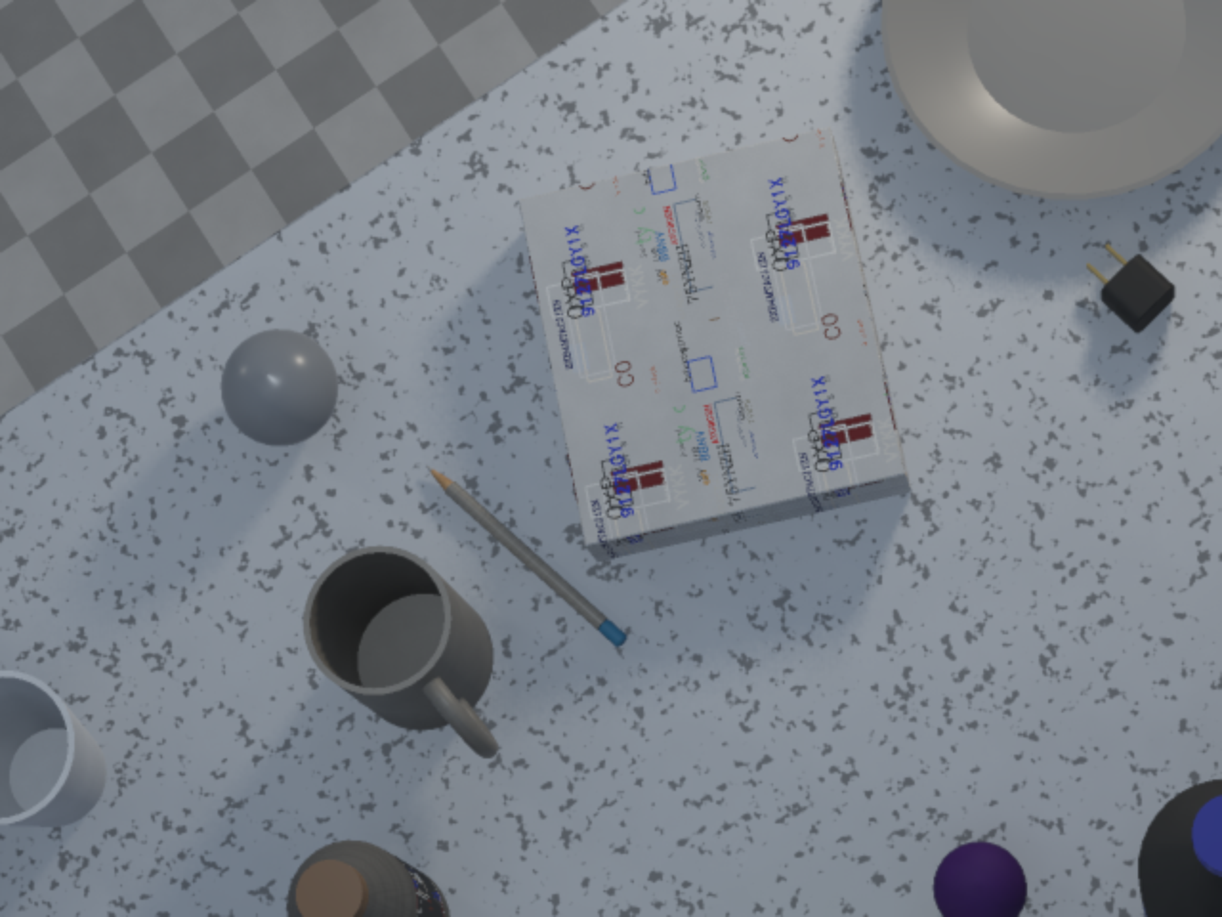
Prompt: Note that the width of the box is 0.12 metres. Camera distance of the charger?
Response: 1.36 metres.

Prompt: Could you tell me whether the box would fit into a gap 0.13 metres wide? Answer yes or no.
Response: Yes.

